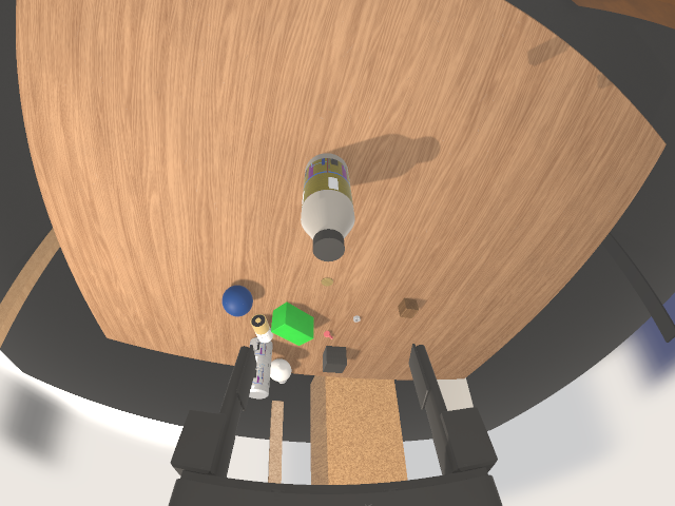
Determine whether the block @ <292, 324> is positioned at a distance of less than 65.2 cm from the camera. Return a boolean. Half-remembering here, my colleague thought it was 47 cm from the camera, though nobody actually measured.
True.
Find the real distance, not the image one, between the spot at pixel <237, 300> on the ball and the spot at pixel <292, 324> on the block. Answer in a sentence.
Between the spot at pixel <237, 300> on the ball and the spot at pixel <292, 324> on the block, the distance is 11.4 cm.
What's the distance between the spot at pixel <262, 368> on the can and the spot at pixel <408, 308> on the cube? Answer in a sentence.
The direct distance between the spot at pixel <262, 368> on the can and the spot at pixel <408, 308> on the cube works out to 32.7 cm.
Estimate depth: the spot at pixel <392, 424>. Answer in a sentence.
The range from the camera to the spot at pixel <392, 424> is 184.4 cm.
